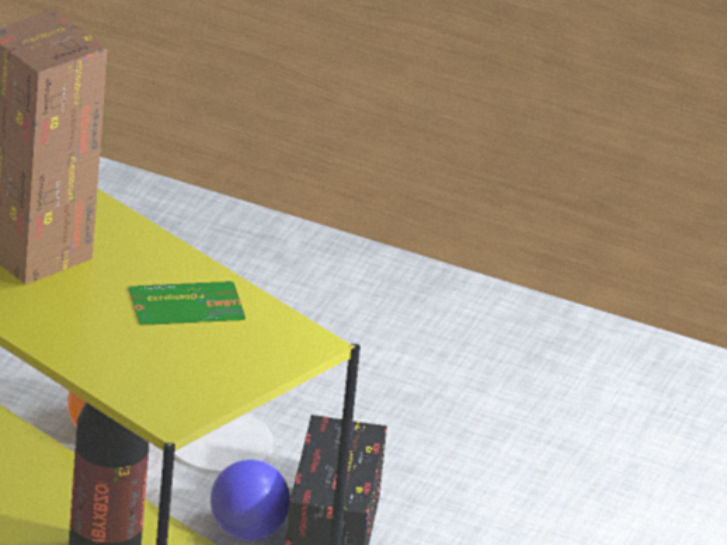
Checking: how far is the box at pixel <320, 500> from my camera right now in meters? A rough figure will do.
5

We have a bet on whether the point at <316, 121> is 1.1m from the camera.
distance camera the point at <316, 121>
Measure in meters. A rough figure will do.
7.1

